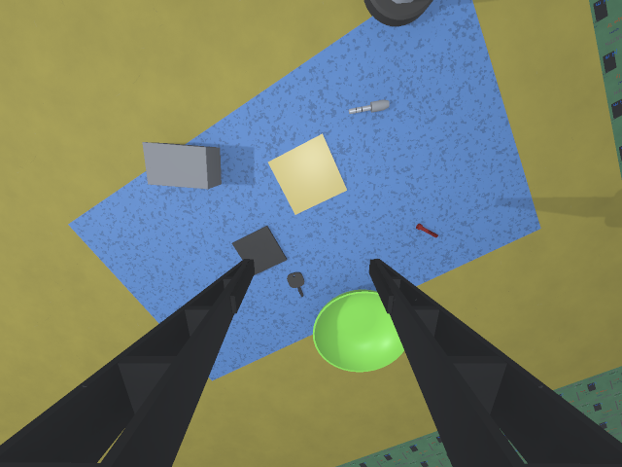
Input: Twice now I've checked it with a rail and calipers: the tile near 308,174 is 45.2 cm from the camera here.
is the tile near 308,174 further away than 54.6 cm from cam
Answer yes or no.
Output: no
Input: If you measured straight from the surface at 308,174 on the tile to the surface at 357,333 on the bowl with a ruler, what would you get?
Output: roughly 36.6 cm
